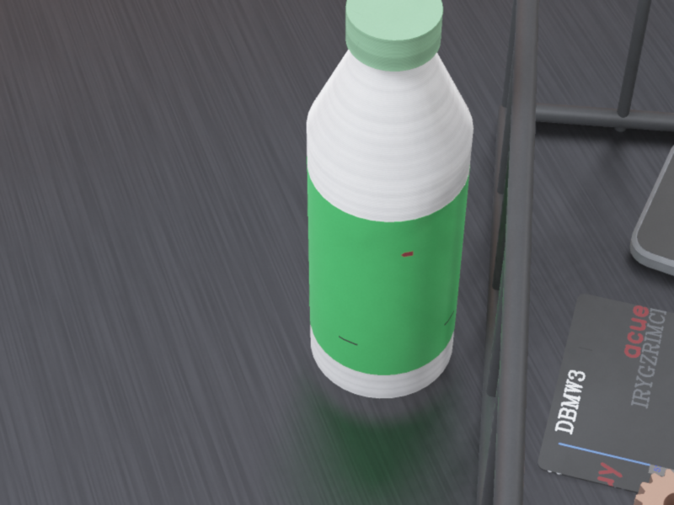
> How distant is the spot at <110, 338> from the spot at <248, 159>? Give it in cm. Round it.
~11 centimeters
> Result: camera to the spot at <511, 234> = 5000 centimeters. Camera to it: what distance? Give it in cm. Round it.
It looks closer to 50 centimeters, so I'd double-check that 5000 centimeters.
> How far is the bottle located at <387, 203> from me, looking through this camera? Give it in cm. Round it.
~52 centimeters
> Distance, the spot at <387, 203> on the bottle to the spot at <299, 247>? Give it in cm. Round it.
~14 centimeters
